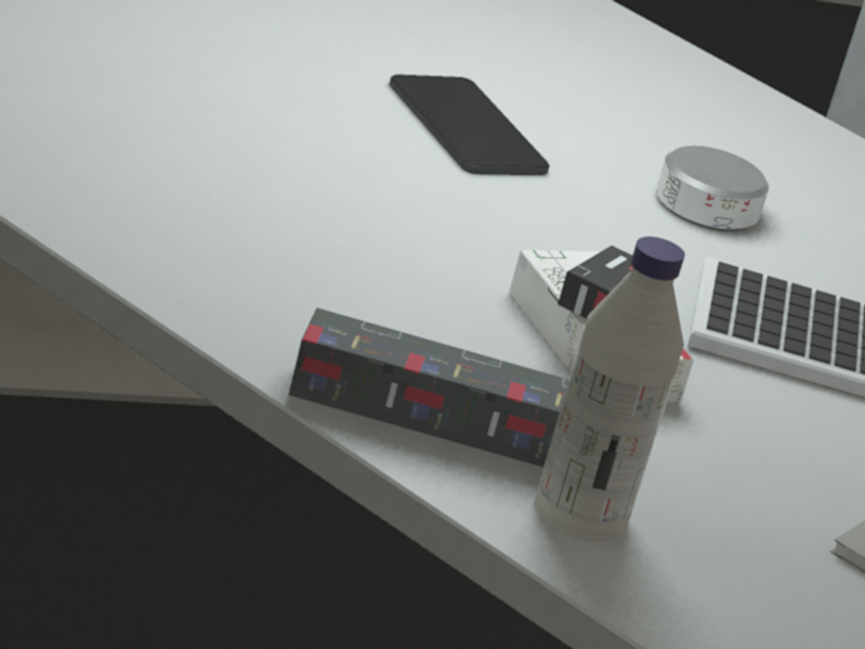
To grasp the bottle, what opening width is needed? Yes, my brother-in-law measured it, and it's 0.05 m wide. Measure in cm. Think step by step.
Physical span = 5.0 cm (as stated)
There's nothing to calculate: the width is 5.0 cm.
